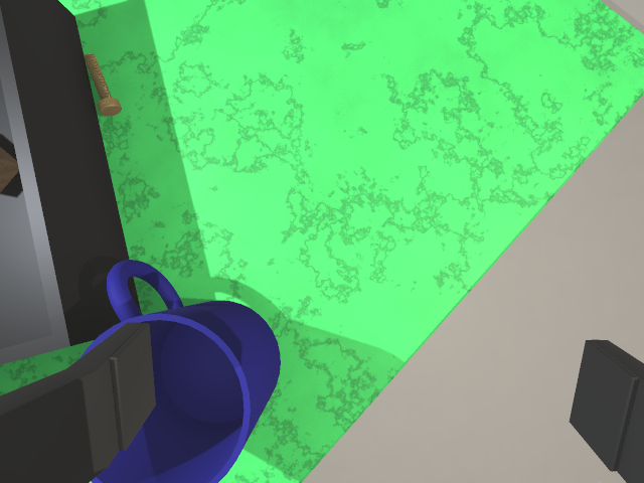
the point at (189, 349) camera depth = 0.29 metres
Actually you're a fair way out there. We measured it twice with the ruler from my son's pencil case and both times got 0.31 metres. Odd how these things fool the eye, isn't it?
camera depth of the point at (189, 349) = 0.31 metres
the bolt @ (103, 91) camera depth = 0.32 metres
